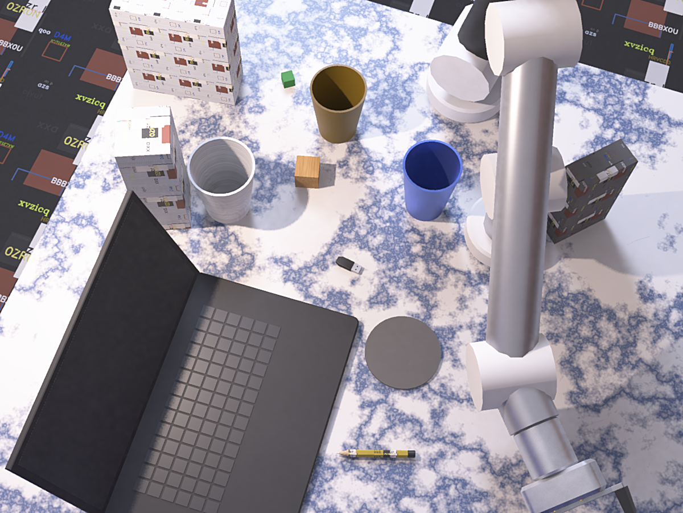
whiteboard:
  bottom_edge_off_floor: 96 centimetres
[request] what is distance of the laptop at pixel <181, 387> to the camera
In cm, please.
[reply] 133
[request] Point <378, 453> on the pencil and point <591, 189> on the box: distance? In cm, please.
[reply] 44
